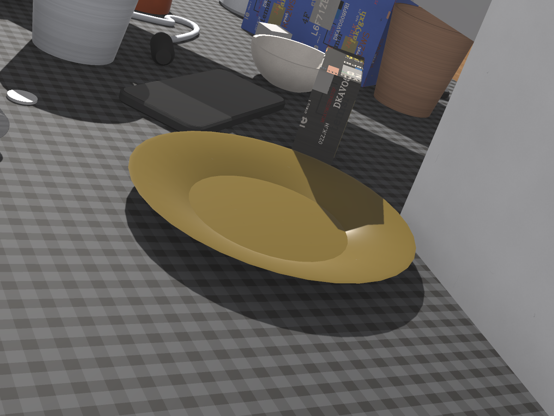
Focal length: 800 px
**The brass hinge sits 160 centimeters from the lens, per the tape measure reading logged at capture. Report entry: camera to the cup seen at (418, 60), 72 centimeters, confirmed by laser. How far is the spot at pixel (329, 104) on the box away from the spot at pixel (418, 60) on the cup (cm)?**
24.1 cm.

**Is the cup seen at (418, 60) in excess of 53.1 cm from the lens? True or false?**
True.

